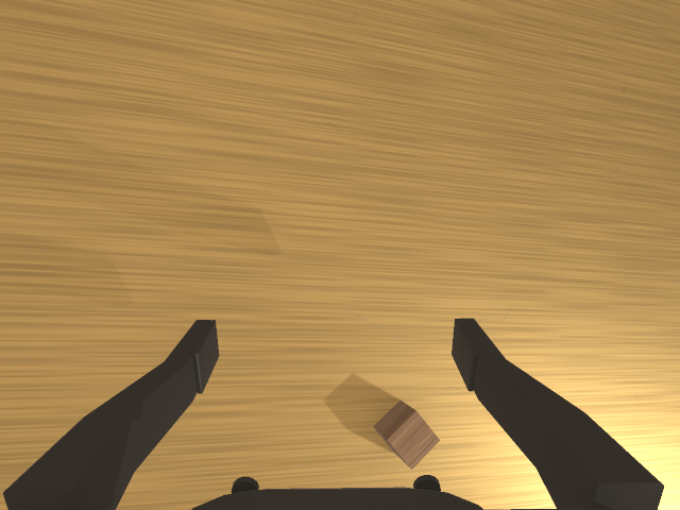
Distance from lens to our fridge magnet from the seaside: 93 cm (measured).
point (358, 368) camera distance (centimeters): 20.9
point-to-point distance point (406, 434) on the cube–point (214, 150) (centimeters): 15.1
